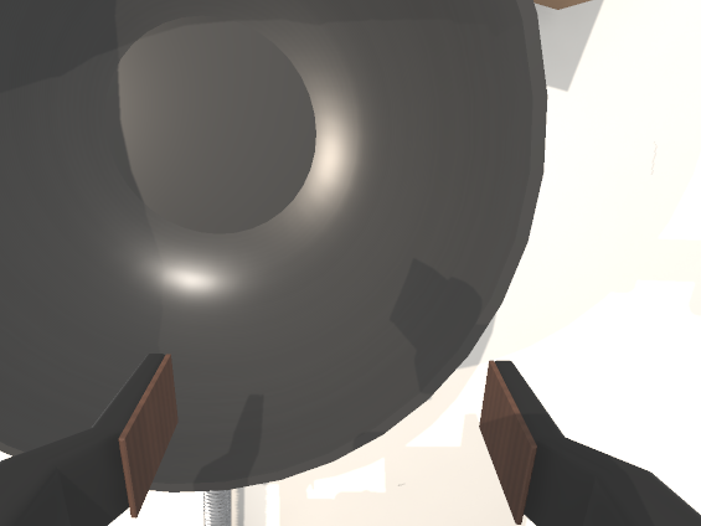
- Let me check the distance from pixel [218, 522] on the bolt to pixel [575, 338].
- 16.8 cm
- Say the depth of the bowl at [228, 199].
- 19.4 cm
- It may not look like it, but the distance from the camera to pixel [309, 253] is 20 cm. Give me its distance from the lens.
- 20 cm
